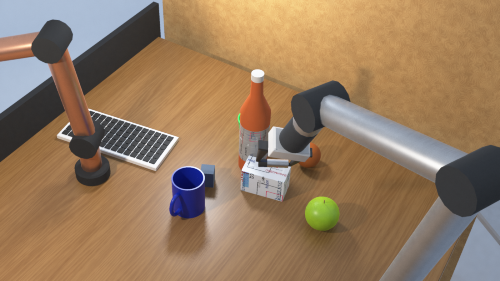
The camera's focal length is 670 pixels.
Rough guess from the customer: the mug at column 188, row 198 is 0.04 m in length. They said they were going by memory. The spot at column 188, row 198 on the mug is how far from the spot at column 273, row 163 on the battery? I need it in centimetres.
Approximately 25 centimetres.
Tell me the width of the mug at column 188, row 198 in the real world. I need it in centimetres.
Probably around 8 centimetres.
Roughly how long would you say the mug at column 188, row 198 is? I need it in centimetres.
13 centimetres or so.
